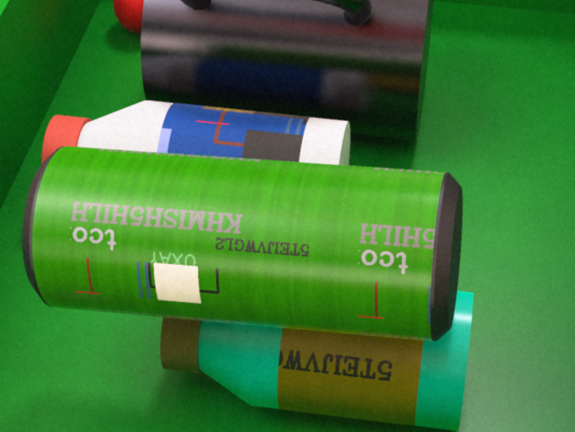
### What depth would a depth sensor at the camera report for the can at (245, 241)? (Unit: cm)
40

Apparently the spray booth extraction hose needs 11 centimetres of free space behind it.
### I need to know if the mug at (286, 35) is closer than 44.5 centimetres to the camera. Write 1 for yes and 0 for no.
0

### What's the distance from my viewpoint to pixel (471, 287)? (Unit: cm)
51.4

